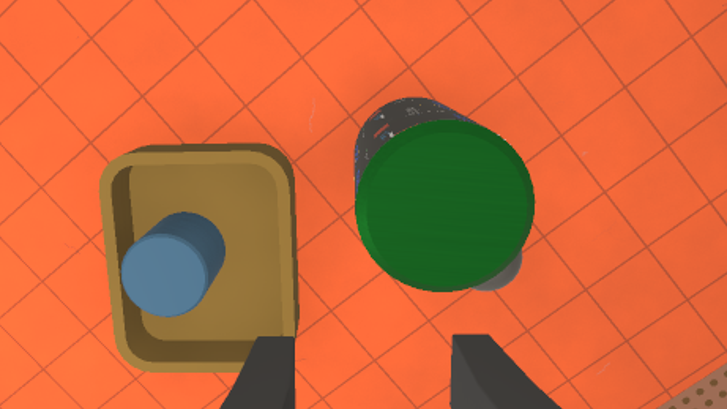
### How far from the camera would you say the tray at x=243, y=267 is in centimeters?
~34.3cm

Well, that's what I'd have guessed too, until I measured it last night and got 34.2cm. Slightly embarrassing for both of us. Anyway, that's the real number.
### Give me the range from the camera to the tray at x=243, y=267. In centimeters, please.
34.2cm

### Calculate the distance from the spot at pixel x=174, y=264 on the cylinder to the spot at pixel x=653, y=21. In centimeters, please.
~28.3cm

